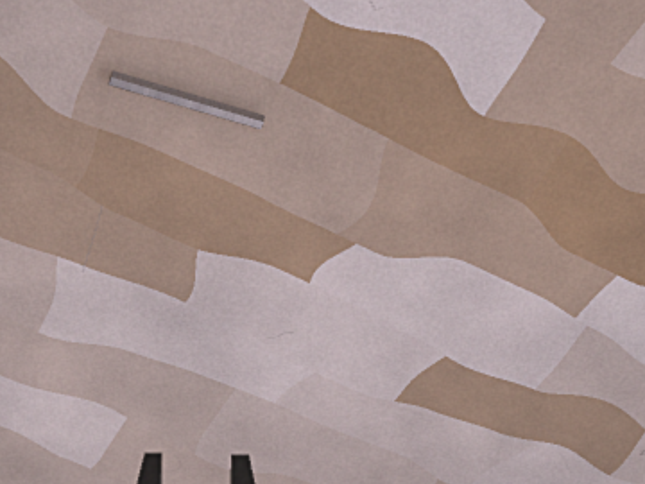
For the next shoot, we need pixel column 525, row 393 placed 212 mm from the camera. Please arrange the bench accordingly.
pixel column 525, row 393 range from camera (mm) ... 269
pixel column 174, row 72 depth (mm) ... 197
